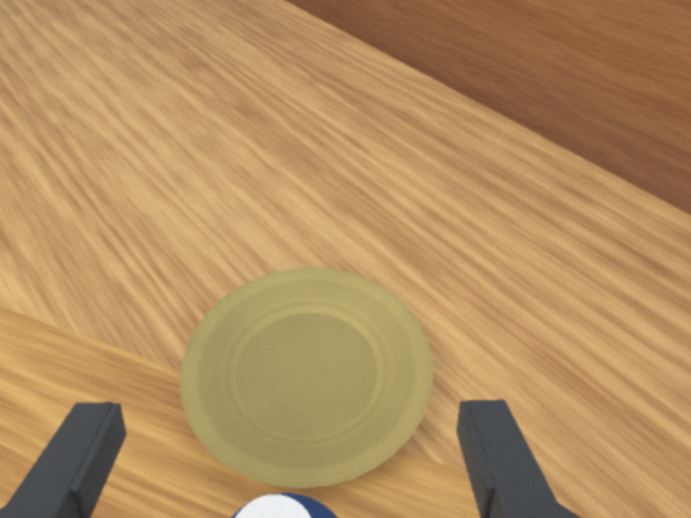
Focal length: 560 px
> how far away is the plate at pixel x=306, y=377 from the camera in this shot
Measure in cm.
Roughly 37.8 centimetres
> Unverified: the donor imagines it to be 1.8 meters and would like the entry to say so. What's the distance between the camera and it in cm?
Roughly 37.8 centimetres
